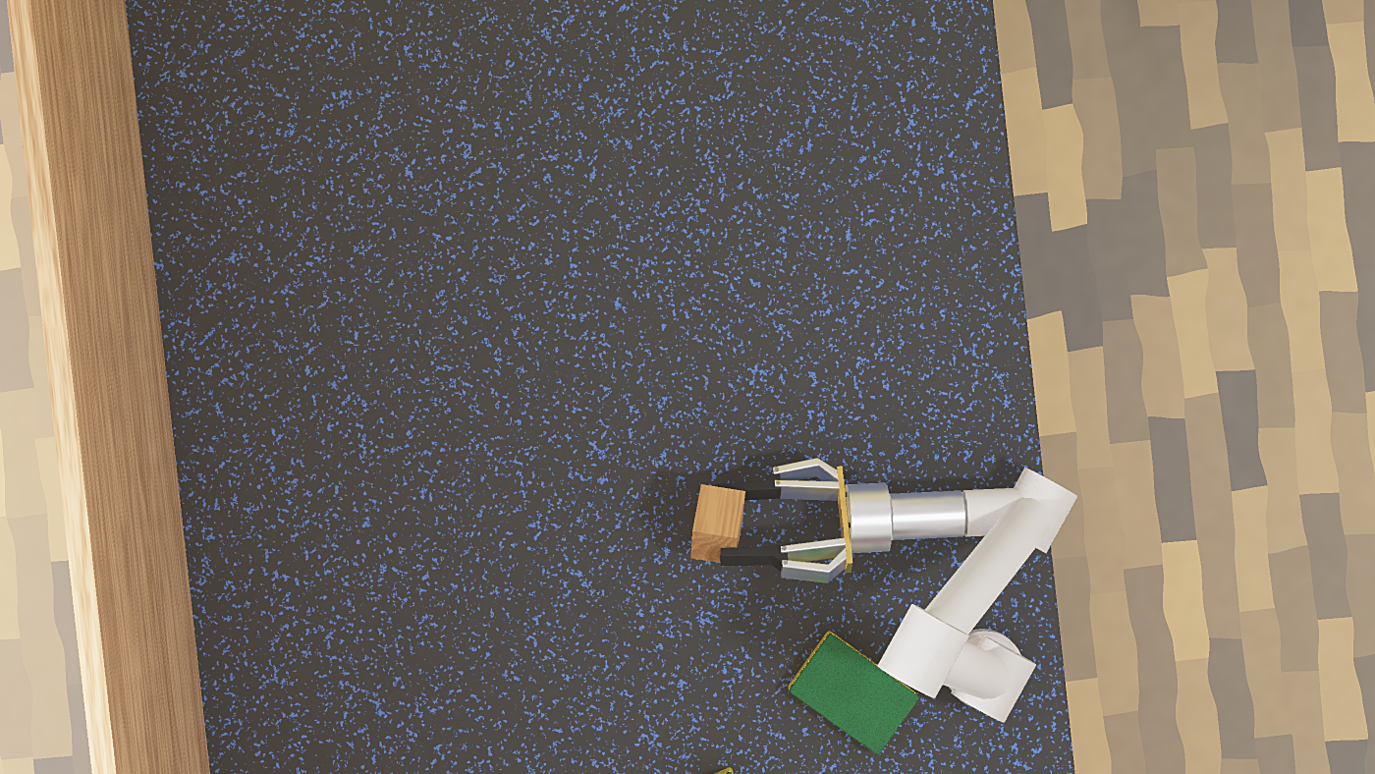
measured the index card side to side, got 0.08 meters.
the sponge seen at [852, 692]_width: 0.07 meters
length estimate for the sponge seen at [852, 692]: 0.11 meters
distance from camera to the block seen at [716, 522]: 2.96 meters
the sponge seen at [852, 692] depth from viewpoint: 3.05 meters
